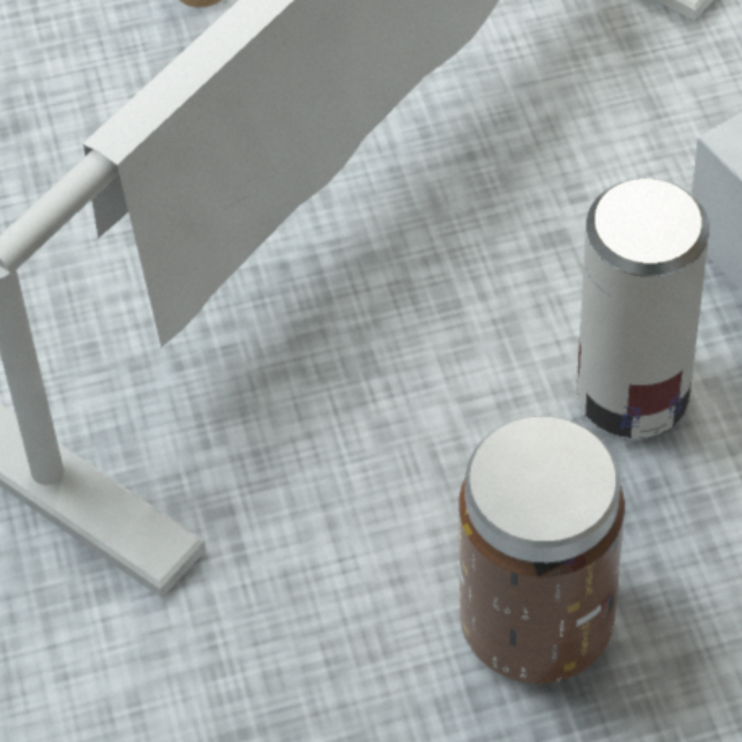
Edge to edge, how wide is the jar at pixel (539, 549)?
7 cm.

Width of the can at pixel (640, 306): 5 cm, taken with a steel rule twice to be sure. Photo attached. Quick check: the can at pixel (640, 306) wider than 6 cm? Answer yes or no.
No.

